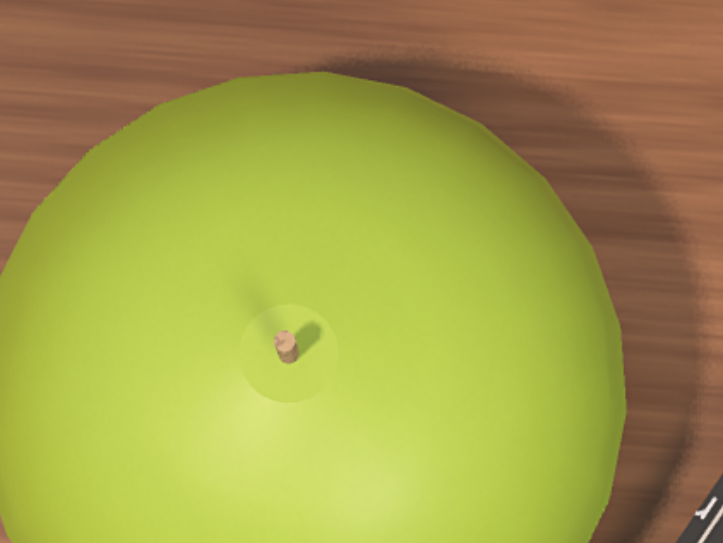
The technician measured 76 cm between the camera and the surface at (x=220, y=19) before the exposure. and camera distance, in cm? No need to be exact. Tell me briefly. Depth: 76 cm.
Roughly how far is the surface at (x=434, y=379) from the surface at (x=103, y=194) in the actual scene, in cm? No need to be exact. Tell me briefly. 6 cm
